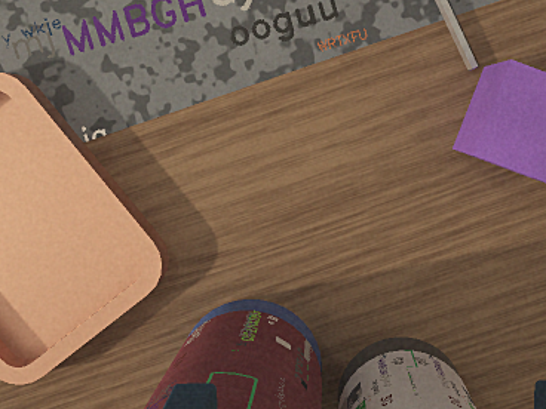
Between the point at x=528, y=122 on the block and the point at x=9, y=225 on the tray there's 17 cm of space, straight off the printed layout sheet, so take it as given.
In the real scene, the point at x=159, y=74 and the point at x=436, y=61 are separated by 9 cm, point to point.
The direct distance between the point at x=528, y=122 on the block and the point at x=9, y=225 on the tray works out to 17 cm.
